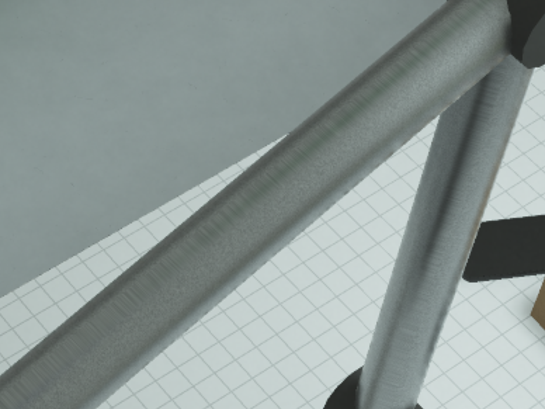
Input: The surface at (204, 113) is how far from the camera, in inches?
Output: about 128.9 inches
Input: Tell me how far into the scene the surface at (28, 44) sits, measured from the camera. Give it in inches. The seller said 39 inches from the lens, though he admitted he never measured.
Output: about 131.5 inches
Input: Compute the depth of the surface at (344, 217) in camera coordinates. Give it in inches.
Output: about 77.4 inches
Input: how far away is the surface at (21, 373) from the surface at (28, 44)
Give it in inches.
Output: about 91.1 inches
